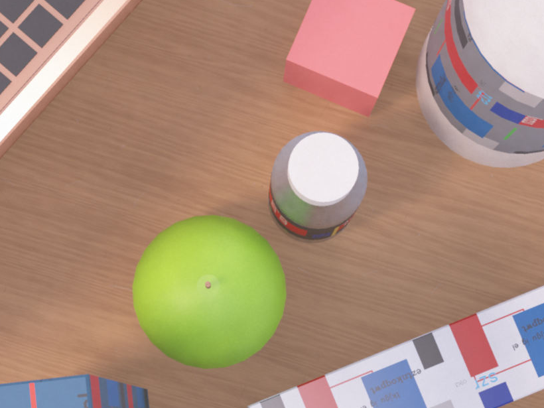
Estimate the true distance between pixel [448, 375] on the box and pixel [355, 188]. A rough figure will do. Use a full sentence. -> Going straight from pixel [448, 375] on the box to pixel [355, 188] covers 4in.
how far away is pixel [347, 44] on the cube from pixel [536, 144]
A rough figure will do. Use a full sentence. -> Between pixel [347, 44] on the cube and pixel [536, 144], the distance is 4in.
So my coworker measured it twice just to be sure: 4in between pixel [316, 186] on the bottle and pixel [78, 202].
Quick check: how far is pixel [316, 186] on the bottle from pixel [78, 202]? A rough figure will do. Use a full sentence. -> Taking depth into account, pixel [316, 186] on the bottle and pixel [78, 202] are 4in apart.
